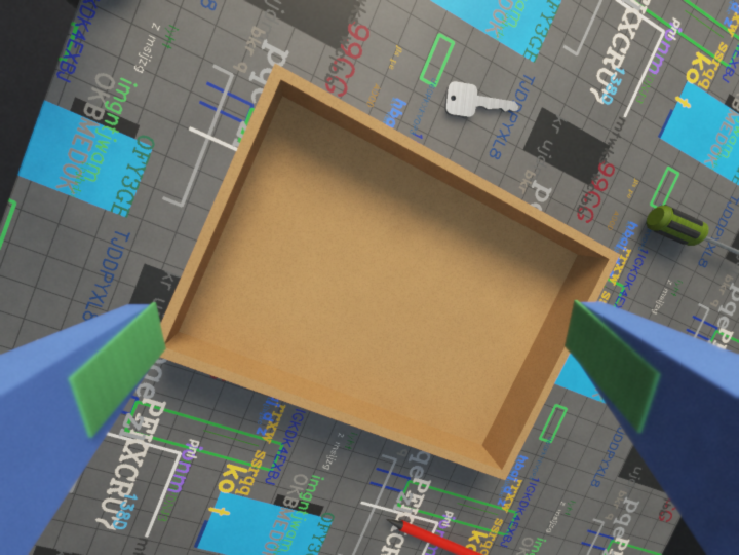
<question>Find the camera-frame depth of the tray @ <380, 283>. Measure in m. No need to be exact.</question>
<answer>0.29 m</answer>
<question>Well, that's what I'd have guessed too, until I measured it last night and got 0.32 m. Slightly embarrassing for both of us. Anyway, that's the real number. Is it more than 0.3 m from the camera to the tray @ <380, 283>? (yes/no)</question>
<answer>Yes</answer>
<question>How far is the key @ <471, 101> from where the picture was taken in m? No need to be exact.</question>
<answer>0.31 m</answer>
